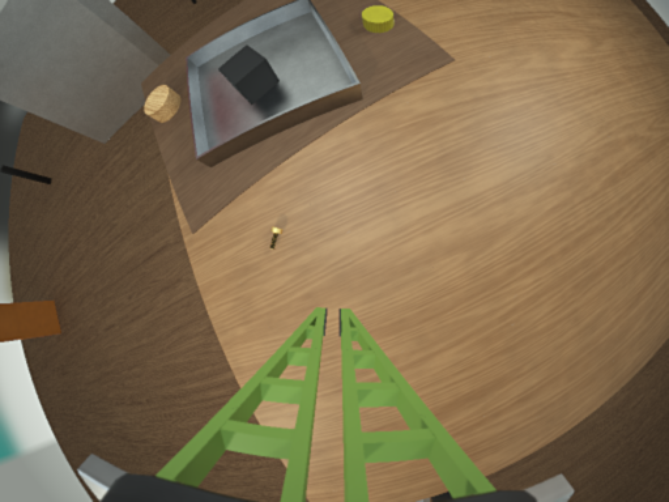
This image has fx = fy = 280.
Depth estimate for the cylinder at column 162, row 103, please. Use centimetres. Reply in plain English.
Around 36.9 centimetres.
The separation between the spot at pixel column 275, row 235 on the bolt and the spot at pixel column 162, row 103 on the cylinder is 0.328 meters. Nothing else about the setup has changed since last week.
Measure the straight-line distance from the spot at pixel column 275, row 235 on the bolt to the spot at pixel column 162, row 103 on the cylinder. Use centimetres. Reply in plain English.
It's 32.8 centimetres.
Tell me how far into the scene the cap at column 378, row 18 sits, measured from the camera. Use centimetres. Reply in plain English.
That's 32.3 centimetres.
